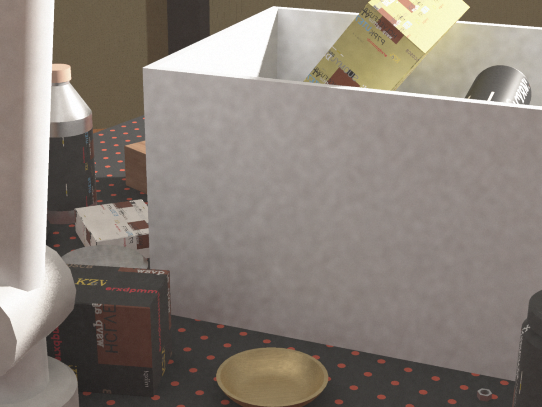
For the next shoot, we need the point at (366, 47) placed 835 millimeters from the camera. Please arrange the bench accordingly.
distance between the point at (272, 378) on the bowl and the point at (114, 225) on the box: 294 millimeters
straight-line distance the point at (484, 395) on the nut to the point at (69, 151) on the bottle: 511 millimeters
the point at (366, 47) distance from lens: 786 millimeters
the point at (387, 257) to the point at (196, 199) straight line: 166 millimeters
